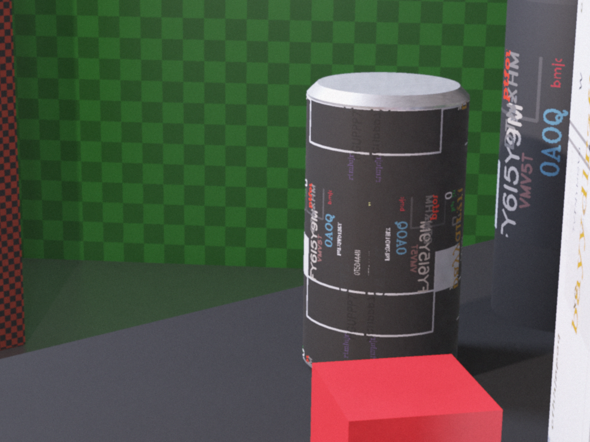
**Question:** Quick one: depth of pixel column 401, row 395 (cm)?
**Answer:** 42 cm

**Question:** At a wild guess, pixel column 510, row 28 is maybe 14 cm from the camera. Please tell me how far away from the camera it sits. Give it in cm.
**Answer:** 61 cm

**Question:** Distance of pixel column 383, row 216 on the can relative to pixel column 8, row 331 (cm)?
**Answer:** 276 cm

